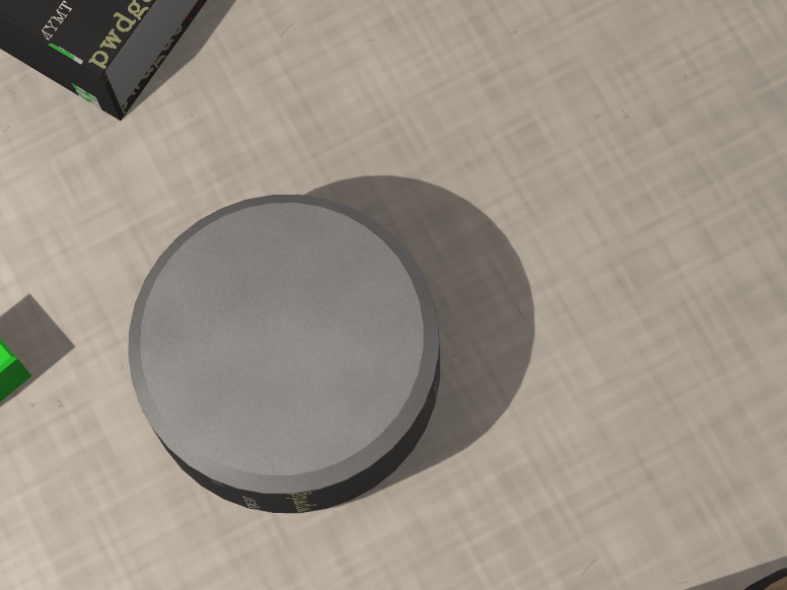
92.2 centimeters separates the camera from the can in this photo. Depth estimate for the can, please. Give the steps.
Distance = 92.2 cm (from the question)
So the depth is 92.2 cm.
